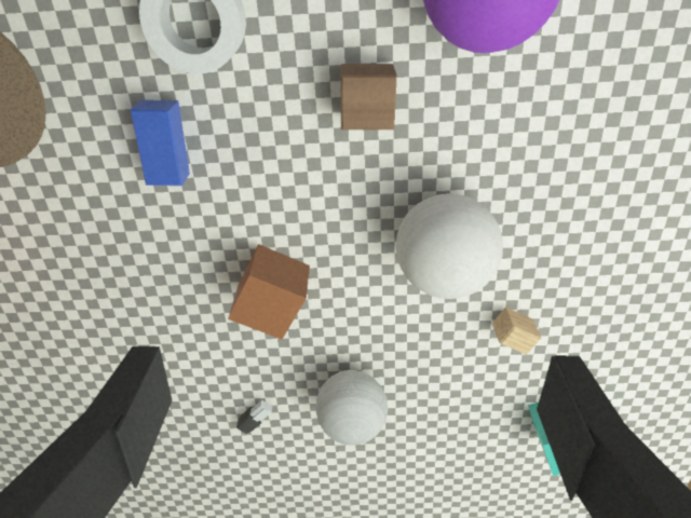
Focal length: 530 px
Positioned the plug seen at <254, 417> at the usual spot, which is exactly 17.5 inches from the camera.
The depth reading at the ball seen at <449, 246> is 11.7 inches.
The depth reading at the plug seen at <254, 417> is 17.5 inches.
